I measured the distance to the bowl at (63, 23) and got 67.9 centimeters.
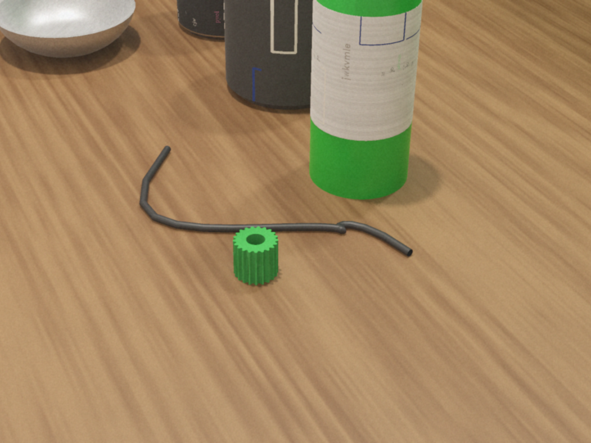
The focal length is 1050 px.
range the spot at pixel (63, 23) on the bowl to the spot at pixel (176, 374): 33.8 centimeters
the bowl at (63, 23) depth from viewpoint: 67.9 centimeters
